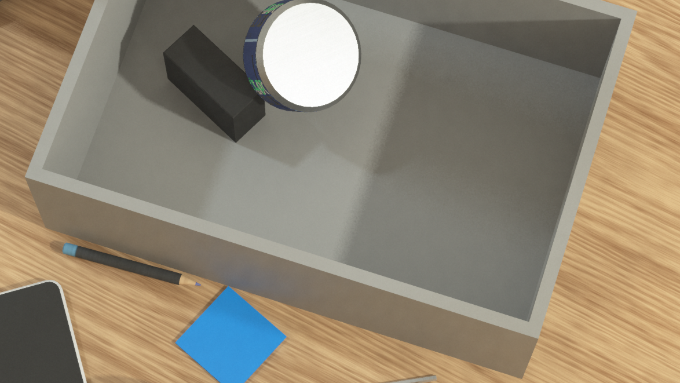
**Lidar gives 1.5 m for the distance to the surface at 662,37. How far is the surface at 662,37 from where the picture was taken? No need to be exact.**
1.5 m

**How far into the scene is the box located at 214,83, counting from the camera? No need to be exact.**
About 1.4 m

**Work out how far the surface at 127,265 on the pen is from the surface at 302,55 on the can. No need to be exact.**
About 0.2 m

